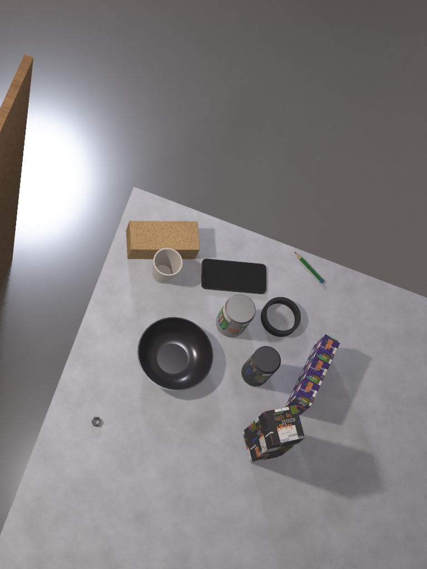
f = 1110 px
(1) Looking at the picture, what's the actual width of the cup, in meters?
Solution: 0.08
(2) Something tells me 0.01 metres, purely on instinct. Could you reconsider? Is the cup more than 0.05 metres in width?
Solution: Yes.
